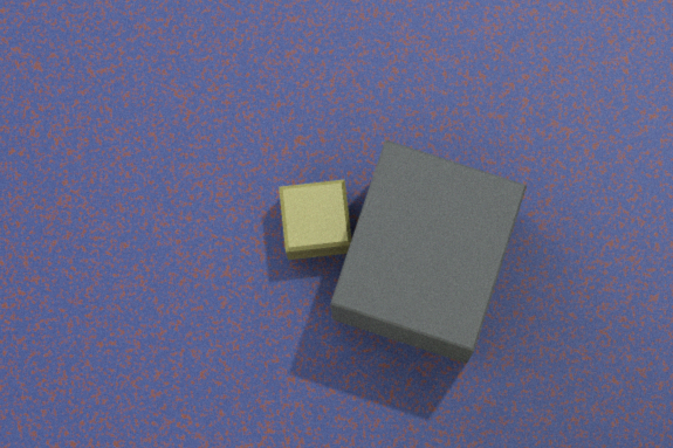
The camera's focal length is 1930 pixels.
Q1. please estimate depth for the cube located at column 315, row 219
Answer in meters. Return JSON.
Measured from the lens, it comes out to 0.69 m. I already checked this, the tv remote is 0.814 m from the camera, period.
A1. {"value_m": 0.69}

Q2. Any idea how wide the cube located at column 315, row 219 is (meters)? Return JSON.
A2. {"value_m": 0.023}

